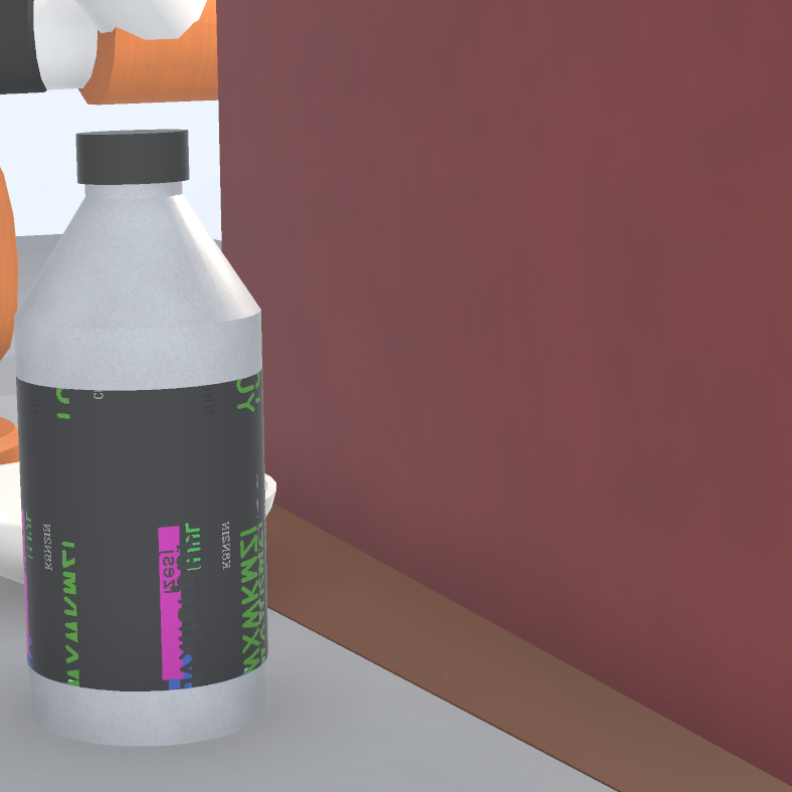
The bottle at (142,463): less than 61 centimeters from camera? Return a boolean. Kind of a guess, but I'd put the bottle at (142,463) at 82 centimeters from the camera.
True.
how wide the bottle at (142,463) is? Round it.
7 centimeters.
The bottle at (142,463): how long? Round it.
16 centimeters.
